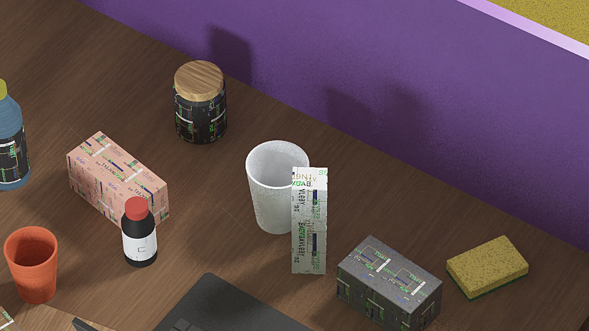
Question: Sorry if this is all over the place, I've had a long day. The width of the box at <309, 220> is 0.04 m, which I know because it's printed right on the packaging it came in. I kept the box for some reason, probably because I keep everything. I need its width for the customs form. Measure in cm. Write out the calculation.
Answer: Actual size = 4.0 cm (given)
There's nothing to calculate: the width is 4.0 cm.
